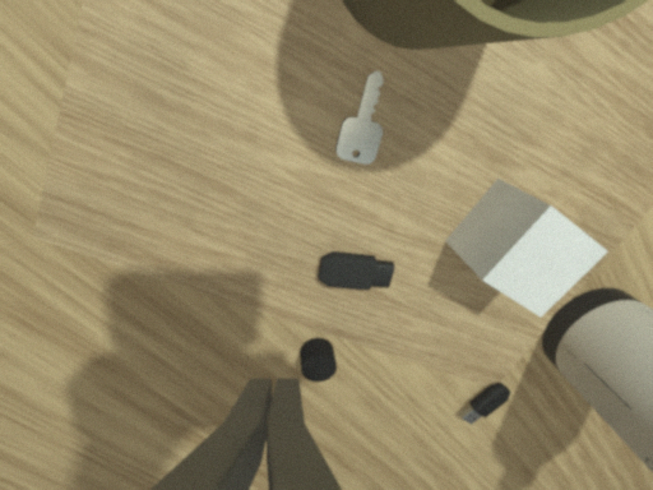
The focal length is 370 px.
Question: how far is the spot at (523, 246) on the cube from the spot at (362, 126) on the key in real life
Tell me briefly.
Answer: About 94 mm, straight-line.

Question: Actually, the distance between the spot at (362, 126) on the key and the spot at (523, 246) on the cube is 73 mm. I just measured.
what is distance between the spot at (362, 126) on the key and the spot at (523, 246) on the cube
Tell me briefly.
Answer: I'll go with the given 73 mm.

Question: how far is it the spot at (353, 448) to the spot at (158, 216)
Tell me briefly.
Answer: I get 176 mm.

